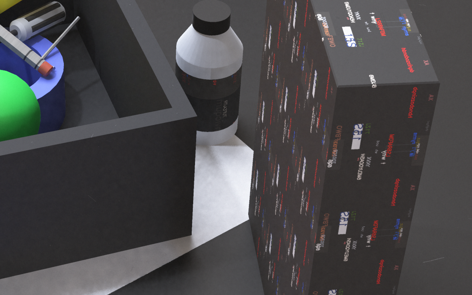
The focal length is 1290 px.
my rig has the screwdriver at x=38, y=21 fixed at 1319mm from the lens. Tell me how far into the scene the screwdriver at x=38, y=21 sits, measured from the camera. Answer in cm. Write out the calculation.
Depth = 131.9 cm (from the question)
There's nothing to calculate: the depth is 131.9 cm.
